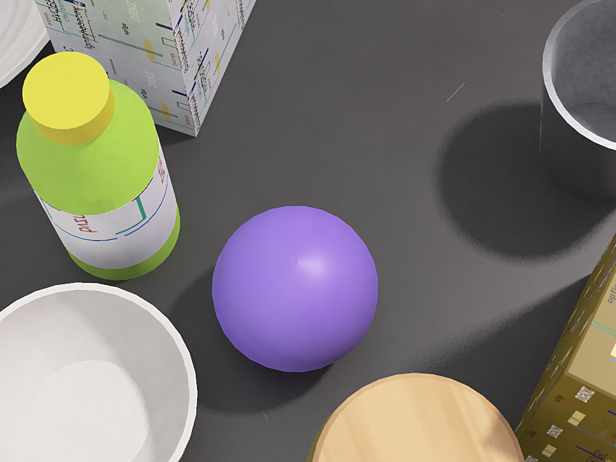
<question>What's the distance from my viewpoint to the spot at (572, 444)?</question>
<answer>421 millimeters</answer>
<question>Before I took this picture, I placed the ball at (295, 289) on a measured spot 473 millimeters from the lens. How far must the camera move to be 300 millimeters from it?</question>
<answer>173 millimeters</answer>
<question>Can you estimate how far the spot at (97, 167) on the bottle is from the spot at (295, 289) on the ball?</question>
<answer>86 millimeters</answer>
